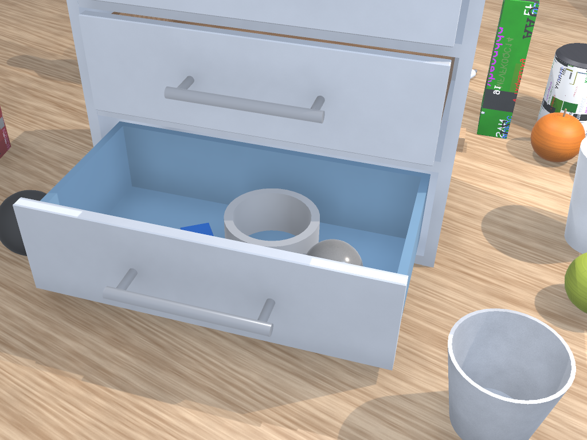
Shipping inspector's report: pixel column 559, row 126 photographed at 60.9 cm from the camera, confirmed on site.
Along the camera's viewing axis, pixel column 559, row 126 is 60.9 cm out.
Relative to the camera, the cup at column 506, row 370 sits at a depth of 41.3 cm.
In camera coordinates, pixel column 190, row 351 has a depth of 44.5 cm.
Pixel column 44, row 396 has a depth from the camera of 41.4 cm.
